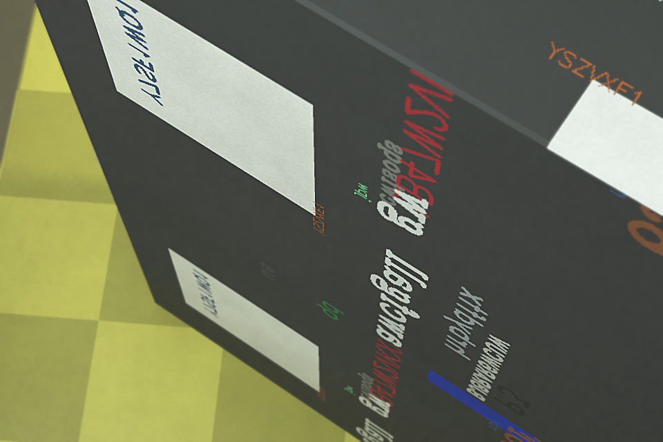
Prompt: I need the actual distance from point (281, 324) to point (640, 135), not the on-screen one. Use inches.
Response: 8.1 in

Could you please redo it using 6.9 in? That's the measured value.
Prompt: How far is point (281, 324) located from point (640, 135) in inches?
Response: 6.9 in

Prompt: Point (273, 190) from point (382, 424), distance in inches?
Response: 5 in

